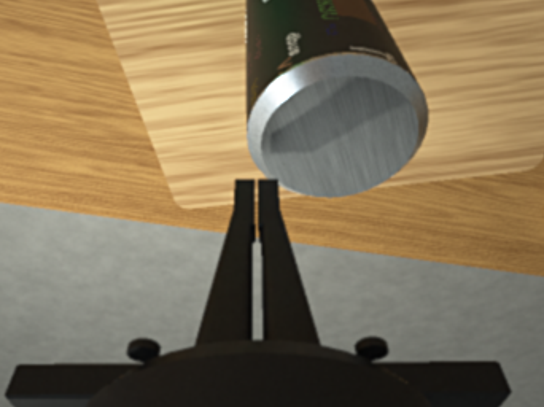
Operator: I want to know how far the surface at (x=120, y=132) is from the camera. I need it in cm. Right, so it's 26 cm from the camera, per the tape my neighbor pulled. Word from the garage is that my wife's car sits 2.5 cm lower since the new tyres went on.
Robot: 26 centimetres
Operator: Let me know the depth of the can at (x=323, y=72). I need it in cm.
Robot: 9.9 centimetres
